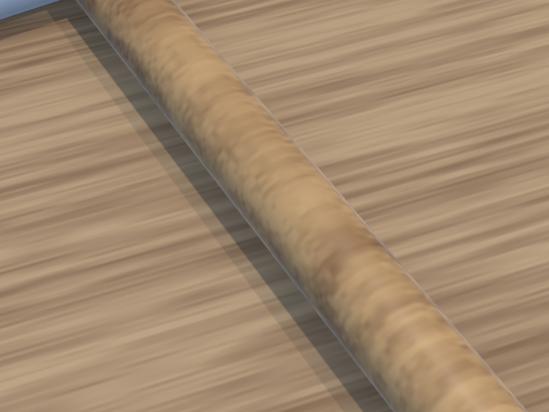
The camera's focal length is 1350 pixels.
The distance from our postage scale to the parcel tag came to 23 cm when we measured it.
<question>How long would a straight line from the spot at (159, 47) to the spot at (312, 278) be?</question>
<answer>10 cm</answer>
